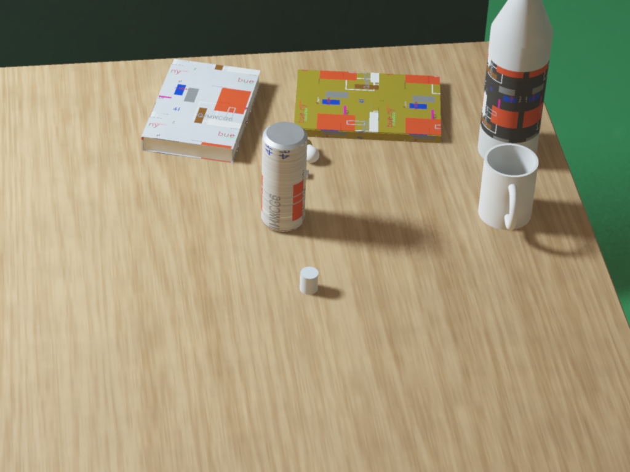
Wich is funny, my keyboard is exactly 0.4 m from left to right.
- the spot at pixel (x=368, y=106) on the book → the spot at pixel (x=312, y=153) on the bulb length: 0.13 m.
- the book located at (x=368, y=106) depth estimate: 2.51 m.
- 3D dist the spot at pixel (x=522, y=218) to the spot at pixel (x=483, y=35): 0.65 m.
